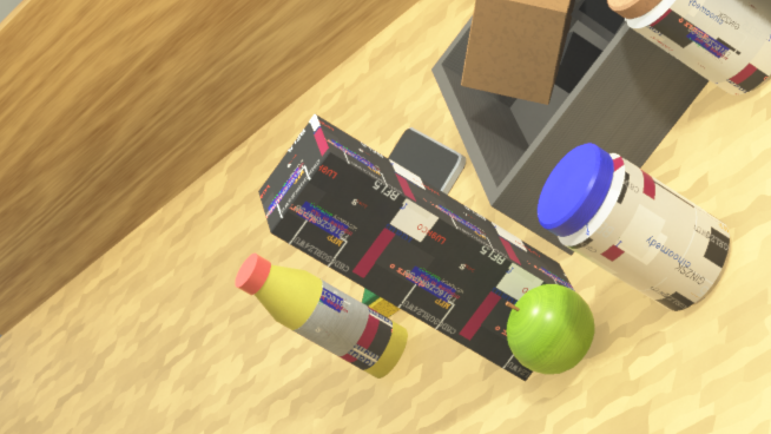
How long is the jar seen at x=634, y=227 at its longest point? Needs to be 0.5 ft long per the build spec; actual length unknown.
0.4 ft

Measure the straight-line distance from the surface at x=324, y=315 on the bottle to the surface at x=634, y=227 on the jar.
1.4 ft

